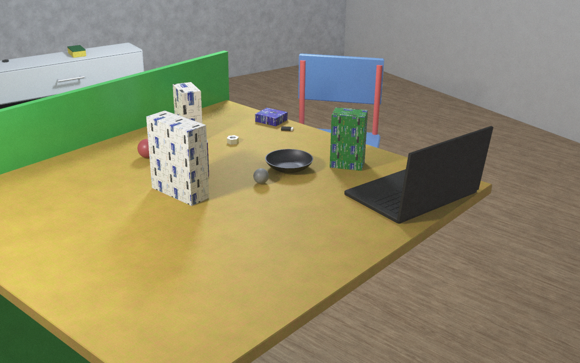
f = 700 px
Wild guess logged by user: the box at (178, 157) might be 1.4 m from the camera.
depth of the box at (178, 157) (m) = 1.8
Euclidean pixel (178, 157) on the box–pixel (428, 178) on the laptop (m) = 0.6
